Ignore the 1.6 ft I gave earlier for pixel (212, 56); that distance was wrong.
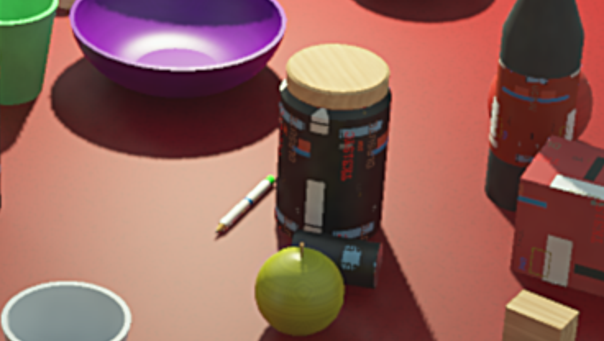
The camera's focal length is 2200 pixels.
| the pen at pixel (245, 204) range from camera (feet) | 5.3 |
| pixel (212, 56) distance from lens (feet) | 6 |
